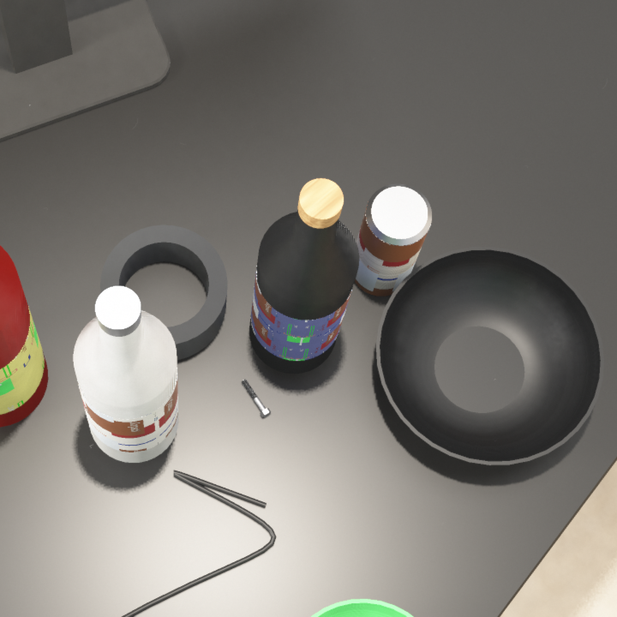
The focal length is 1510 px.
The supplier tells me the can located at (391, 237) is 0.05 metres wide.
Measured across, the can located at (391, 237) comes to 0.05 metres.
